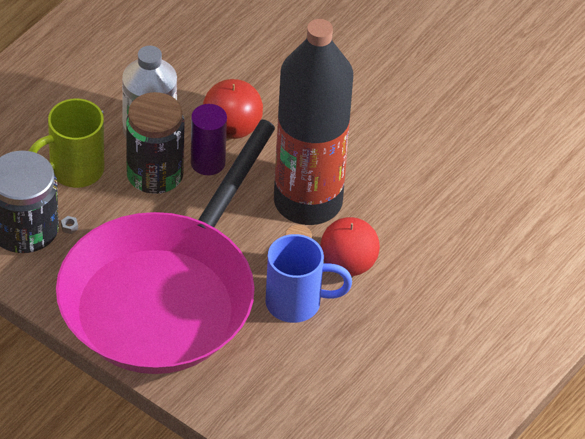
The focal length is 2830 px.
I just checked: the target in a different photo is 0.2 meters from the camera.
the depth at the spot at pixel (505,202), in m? 3.6
